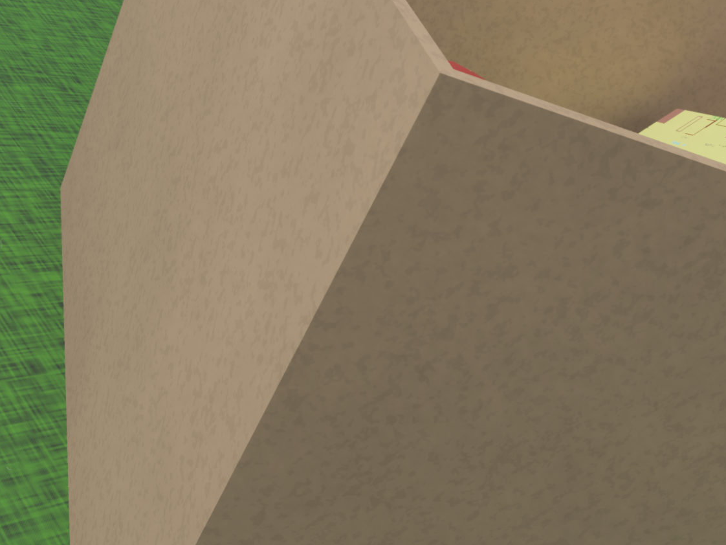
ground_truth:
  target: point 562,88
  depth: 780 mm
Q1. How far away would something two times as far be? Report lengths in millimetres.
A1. 1560 mm.

